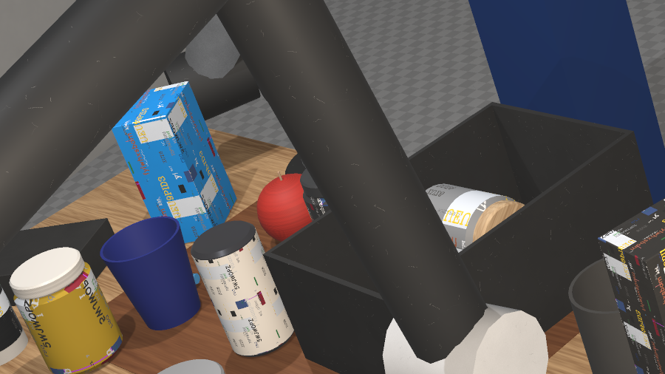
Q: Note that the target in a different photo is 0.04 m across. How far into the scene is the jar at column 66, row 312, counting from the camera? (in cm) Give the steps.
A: Real span ≈ 8.0 cm
Edge pixels: (29, 330), (102, 293)
Span in the image = sqrt((102 - 29)^2 + (330 - 293)^2) = 82 px
Focal length ≈ 1600 px
Depth = focal length * real span / span in the image = 1600 * 8.0 / 82 = 156.1 cm
